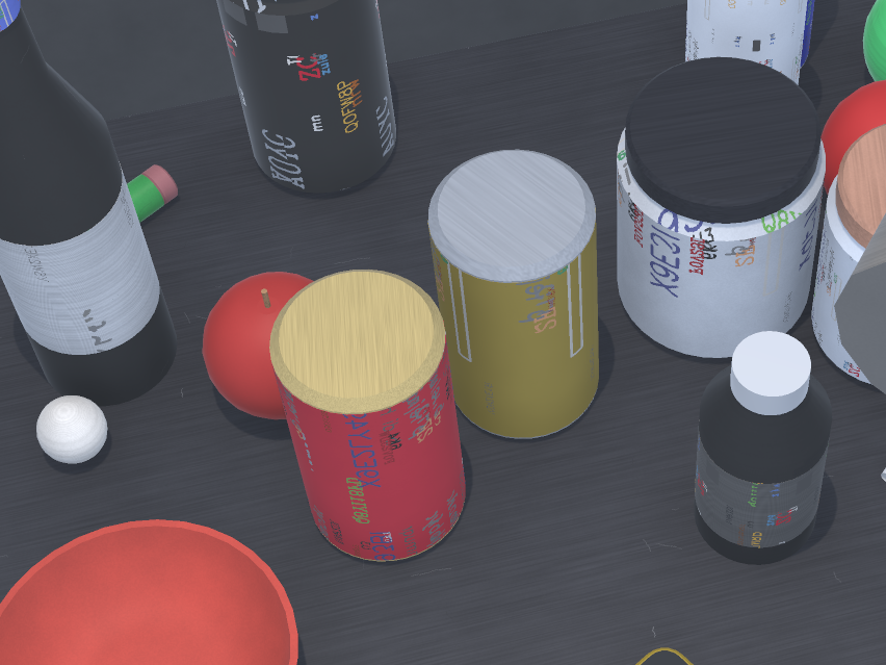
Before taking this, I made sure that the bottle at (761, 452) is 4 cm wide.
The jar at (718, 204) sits 63 cm from the camera.
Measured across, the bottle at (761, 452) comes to 4 cm.
